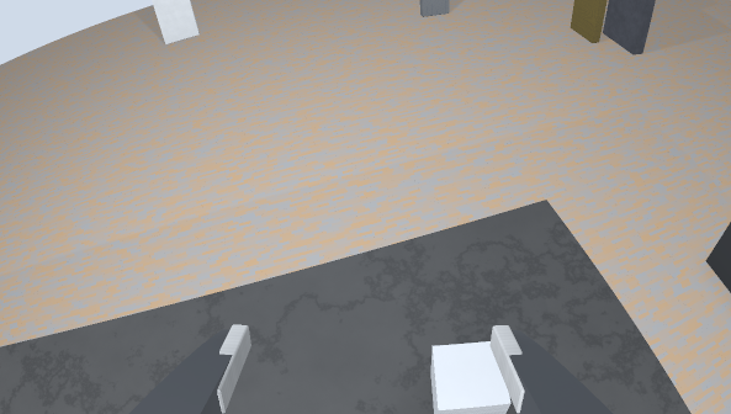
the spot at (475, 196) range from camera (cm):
174
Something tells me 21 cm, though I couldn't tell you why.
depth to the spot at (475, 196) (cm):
174
